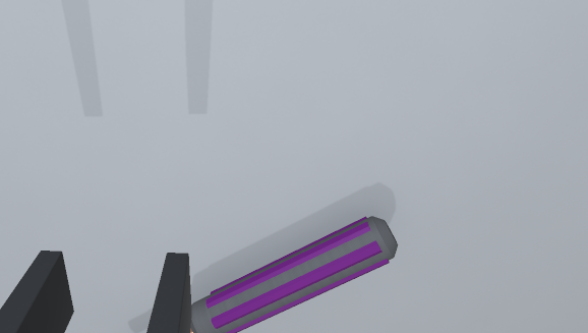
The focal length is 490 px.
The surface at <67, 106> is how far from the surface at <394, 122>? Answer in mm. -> Looks like 100 millimeters.
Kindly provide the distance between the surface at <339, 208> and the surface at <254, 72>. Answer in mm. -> Looks like 56 millimeters.
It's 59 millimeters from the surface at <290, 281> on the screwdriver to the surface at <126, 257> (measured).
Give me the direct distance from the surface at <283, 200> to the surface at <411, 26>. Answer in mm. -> Straight line: 67 millimeters.
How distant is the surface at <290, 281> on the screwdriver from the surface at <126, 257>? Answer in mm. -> From what you told me, 59 millimeters.
